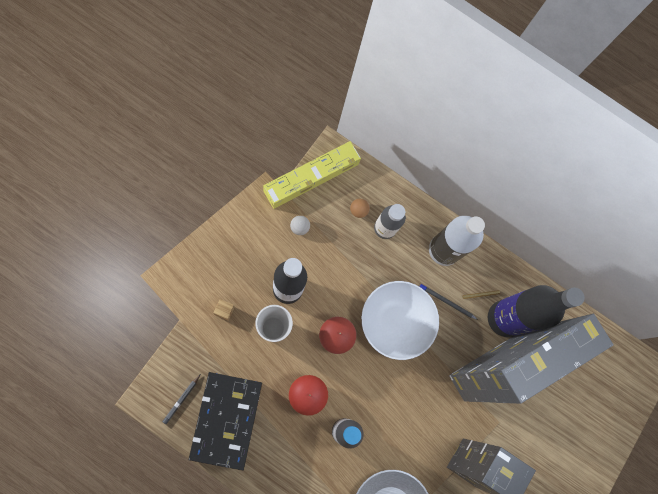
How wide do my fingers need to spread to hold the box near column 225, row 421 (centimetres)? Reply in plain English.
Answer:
I'd estimate 9.8 cm.
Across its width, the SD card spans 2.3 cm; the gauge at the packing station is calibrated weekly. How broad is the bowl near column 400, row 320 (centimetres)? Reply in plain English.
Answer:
I'd estimate 15.1 cm.
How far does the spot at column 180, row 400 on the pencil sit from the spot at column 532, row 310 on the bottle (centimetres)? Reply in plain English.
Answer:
Roughly 66.1 cm.
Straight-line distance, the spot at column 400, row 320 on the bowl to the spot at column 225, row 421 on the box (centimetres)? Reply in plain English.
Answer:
Close to 39.2 cm.
